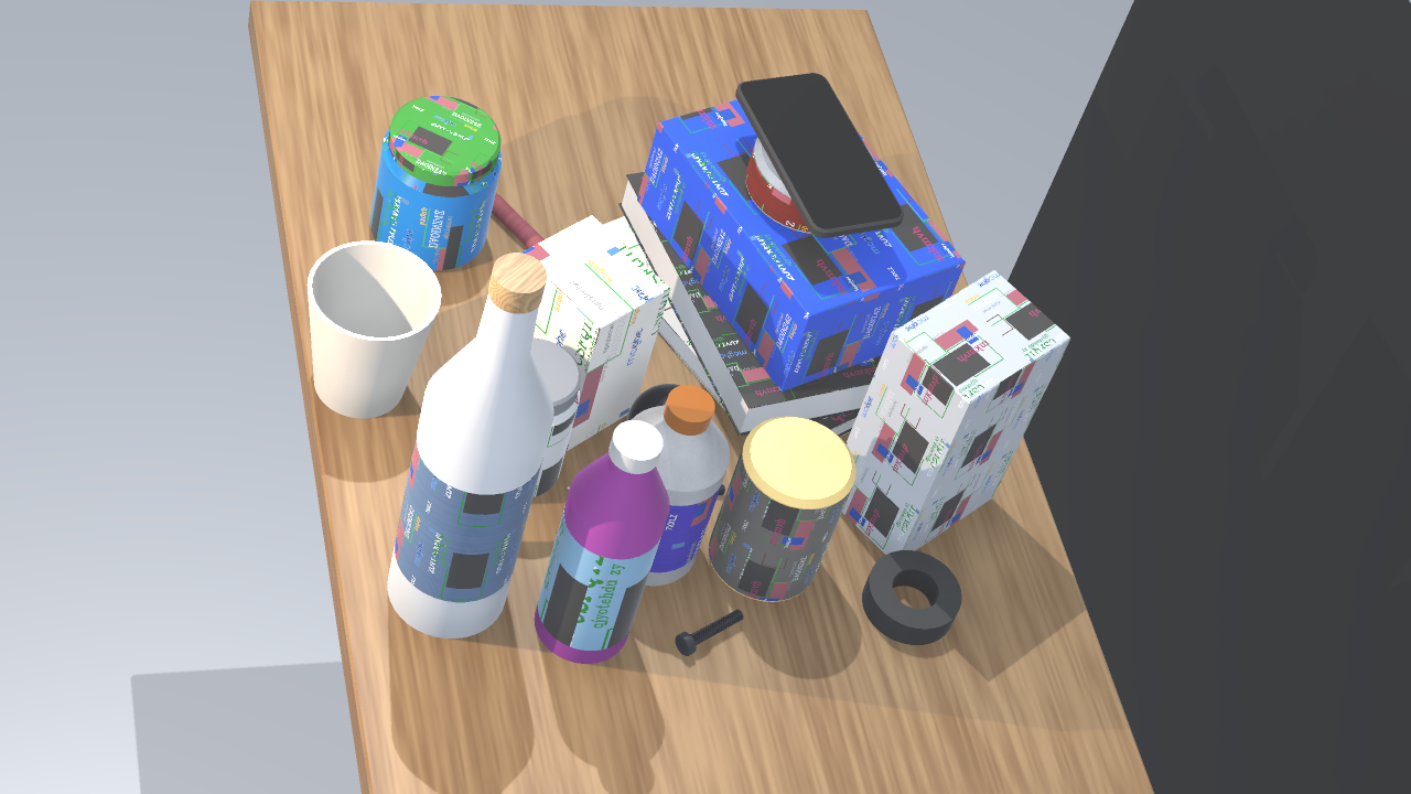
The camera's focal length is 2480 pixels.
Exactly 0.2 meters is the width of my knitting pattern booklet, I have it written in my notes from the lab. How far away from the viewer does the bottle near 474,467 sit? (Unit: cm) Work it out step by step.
Actual size ≈ 7.4 cm
Edge pixels: (418, 429), (542, 460)
Apparent size = √((542 − 418)² + (460 − 429)²) = 128 px
Depth = focal length × actual size / apparent size = 2480 × 7.4 / 128 = 143.4 cm
